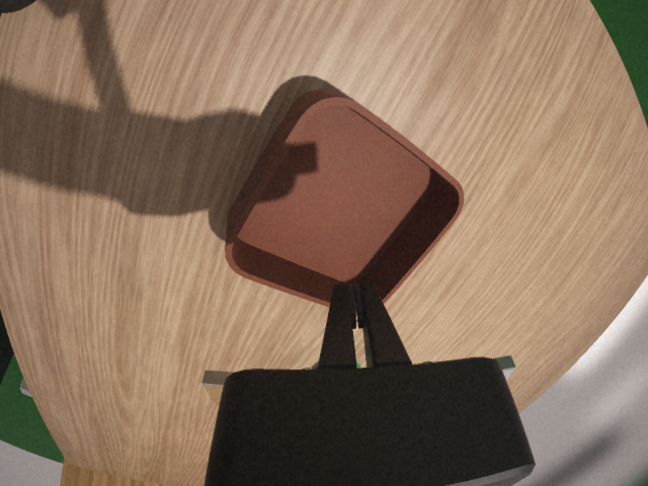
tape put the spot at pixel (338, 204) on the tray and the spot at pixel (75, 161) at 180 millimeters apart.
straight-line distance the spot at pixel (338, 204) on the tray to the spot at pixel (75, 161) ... 180 millimeters
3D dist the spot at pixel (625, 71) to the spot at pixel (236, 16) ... 383 millimeters
